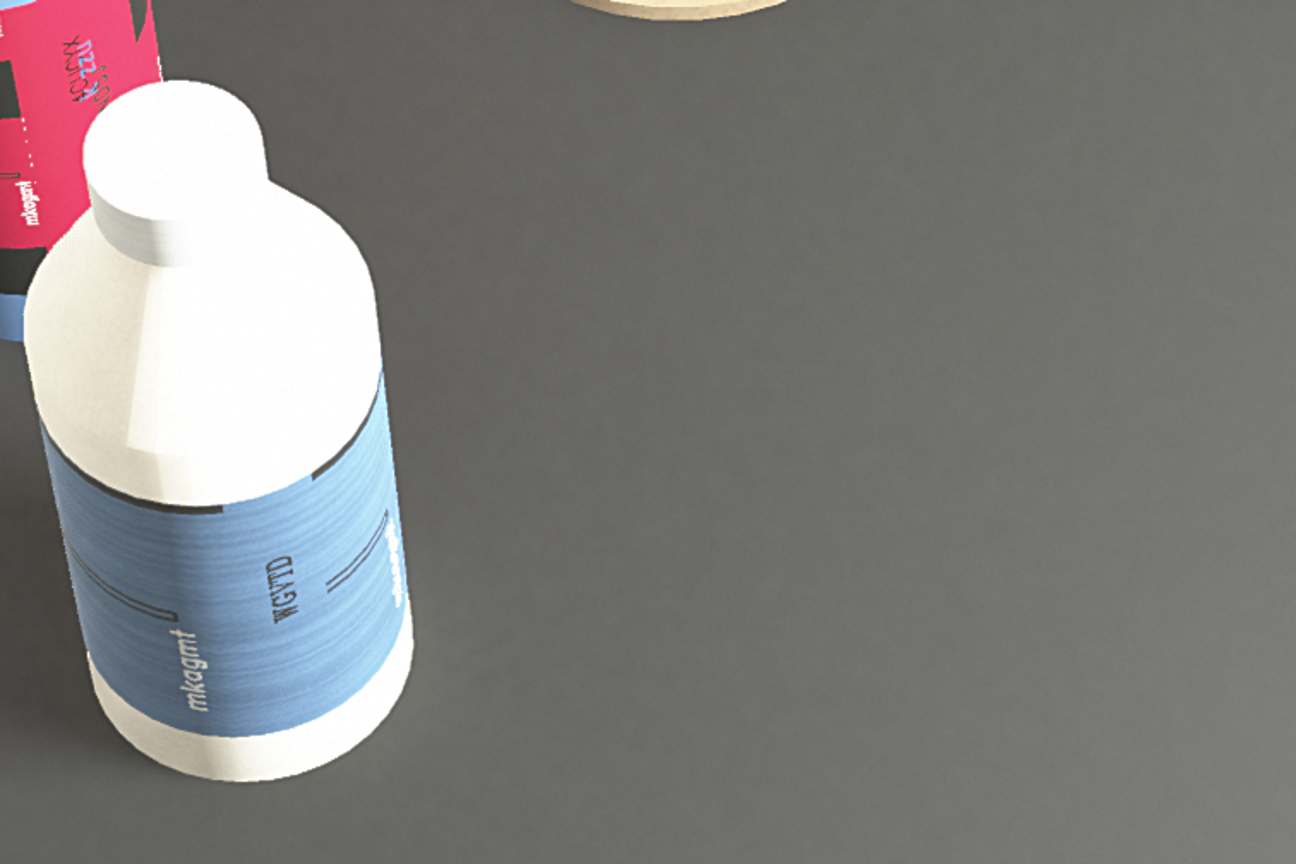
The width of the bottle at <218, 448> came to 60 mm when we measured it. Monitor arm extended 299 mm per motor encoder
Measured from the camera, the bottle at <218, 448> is 959 mm away.
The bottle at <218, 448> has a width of 60 mm.
